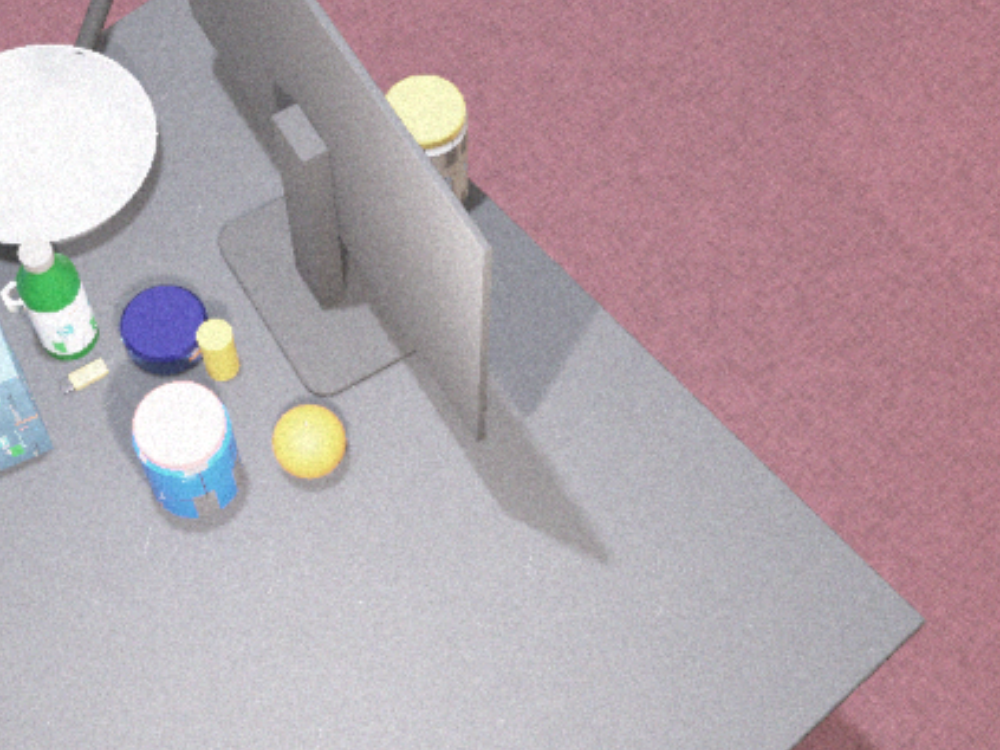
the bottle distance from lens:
1.62 m
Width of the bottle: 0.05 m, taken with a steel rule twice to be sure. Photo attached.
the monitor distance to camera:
1.47 m
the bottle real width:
0.05 m
